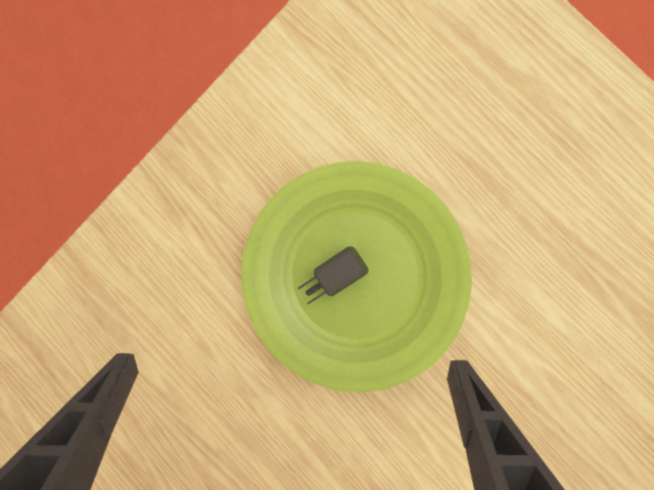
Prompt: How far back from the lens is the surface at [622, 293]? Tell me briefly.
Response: Depth: 13.2 inches.

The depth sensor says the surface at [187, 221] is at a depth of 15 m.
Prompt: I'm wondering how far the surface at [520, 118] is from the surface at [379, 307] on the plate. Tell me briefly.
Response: Estimated: 6.6 inches.

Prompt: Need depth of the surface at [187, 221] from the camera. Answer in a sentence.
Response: I think there's been a mix-up: it looks like 15.3 inches, not 15 m.

